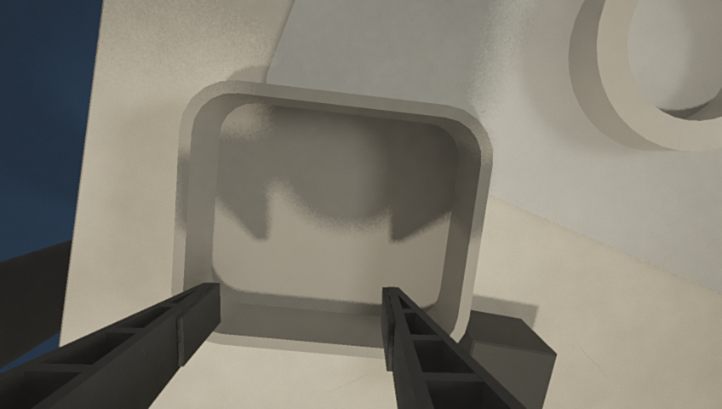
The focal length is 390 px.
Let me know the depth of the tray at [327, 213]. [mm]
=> 211 mm.
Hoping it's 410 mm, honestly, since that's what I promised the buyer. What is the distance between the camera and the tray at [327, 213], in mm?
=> 211 mm.
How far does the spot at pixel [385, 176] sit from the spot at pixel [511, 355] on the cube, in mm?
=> 108 mm.
